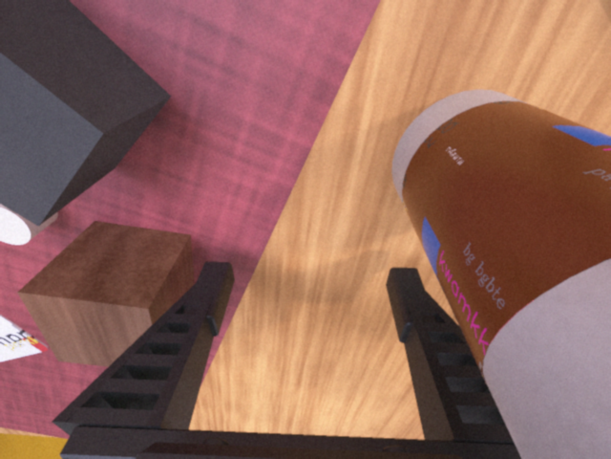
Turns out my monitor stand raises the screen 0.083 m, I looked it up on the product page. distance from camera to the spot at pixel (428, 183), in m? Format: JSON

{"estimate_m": 0.071}

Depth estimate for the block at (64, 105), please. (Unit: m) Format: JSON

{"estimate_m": 0.057}

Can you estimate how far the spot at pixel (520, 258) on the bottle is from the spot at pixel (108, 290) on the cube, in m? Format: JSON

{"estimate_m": 0.106}

